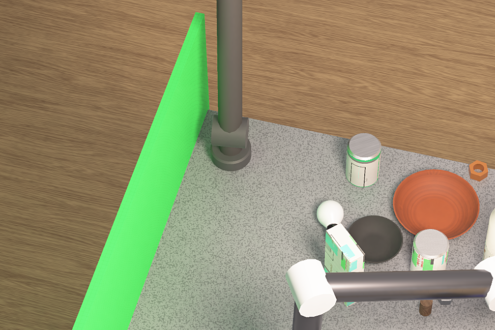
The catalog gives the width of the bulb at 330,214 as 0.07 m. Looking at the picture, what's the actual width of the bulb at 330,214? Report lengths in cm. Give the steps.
Physical size = 7.0 cm (as stated)
No estimate is needed, so the answer is 7.0 cm.
